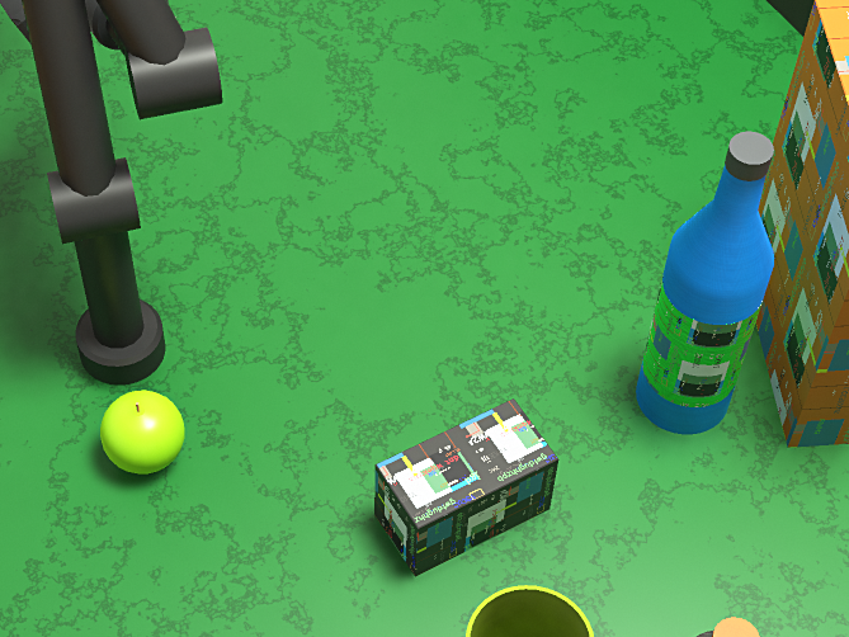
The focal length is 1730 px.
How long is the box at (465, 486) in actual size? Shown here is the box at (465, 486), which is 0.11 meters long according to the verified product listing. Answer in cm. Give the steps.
True size ≈ 11.0 cm, as given
No estimate is needed, so the answer is 11.0 cm.
